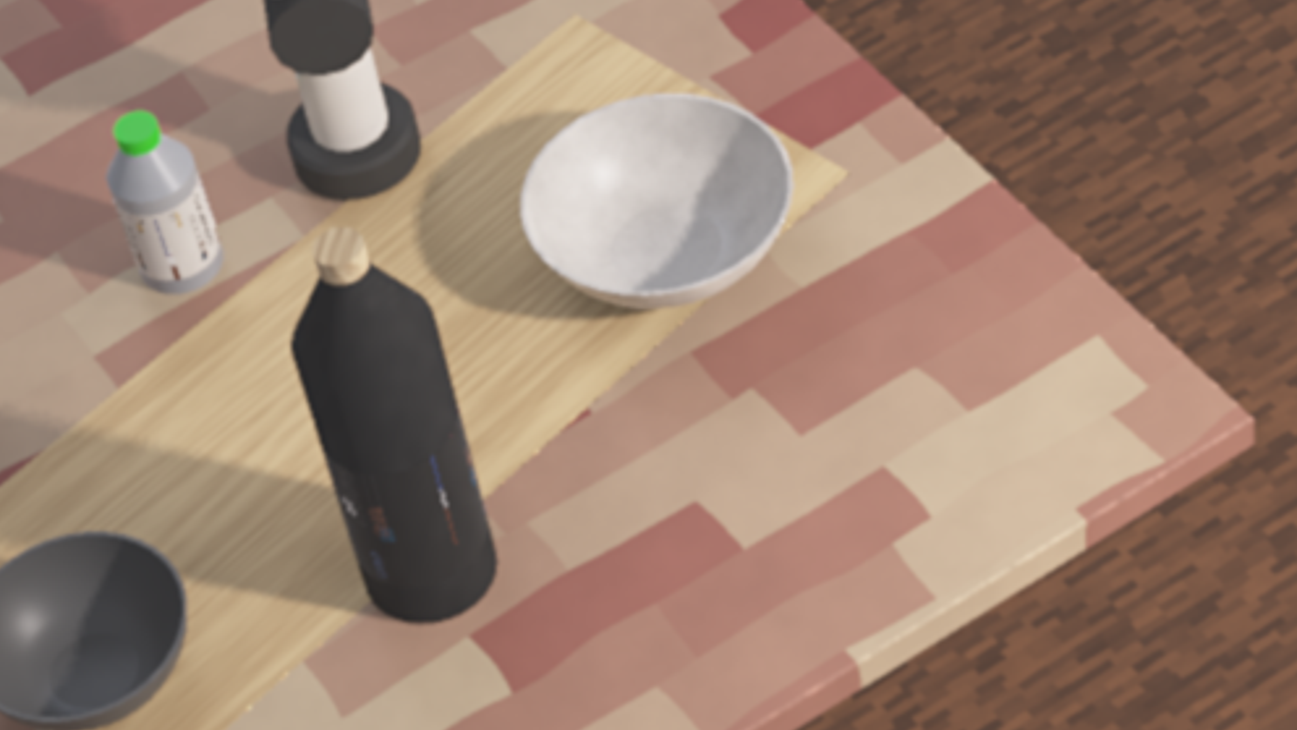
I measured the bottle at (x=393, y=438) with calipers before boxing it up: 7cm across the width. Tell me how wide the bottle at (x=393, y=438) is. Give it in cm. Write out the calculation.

True size ~ 7.0 cm, as given
No estimate is needed, so the answer is 7.0 cm.
